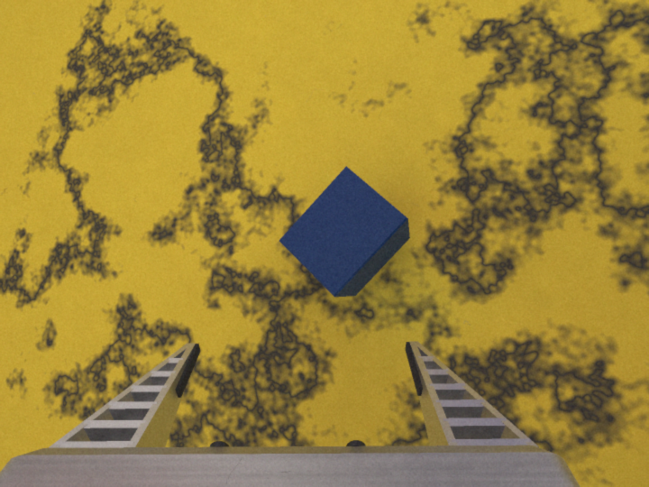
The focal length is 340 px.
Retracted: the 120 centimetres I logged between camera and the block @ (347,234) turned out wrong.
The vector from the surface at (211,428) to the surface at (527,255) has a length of 21.7 centimetres.
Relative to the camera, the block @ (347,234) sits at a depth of 15.5 centimetres.
